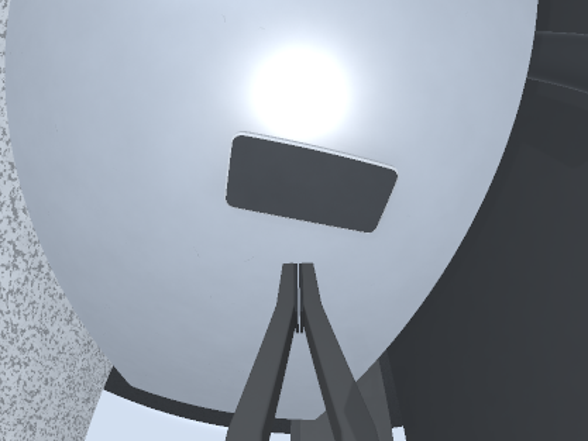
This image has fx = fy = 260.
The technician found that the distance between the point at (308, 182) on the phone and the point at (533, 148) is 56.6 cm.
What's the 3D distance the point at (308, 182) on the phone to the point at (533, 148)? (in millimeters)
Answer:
The stated value is 566 millimeters.
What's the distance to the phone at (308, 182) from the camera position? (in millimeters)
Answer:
It's 213 millimeters away.
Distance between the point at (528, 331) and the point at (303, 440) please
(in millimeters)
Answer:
1165 millimeters
